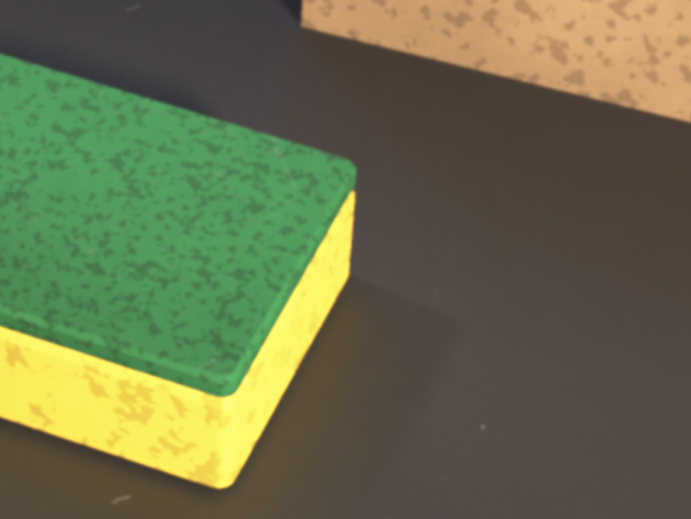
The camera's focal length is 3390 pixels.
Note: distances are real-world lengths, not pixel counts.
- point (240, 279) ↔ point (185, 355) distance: 2.3 cm
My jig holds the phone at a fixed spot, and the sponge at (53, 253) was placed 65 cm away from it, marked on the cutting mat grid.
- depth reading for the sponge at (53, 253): 65 cm
